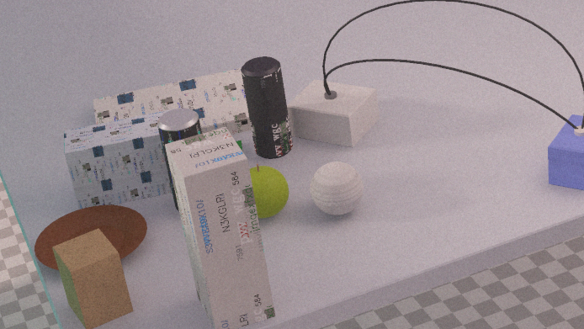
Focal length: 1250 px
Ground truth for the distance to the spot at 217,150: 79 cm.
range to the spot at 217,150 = 79 cm
